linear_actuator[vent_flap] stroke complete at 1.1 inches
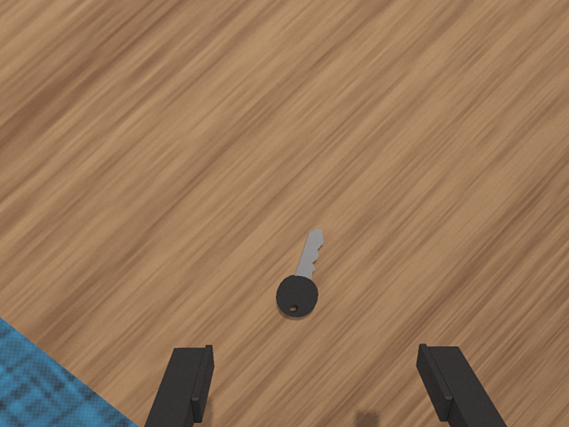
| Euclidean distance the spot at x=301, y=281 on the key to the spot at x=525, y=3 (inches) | 7.1 |
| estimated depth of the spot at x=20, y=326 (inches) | 6.3 |
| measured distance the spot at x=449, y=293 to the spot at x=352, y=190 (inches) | 3 |
